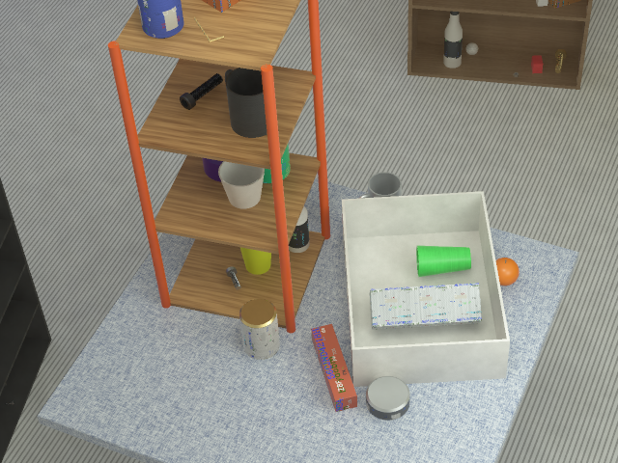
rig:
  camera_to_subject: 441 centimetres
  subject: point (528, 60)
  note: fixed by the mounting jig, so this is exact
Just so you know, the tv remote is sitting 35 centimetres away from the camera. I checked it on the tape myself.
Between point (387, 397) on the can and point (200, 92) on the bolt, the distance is 68 centimetres.
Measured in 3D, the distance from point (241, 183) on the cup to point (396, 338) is 44 centimetres.
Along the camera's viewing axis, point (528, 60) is 441 centimetres out.
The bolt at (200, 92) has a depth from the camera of 240 centimetres.
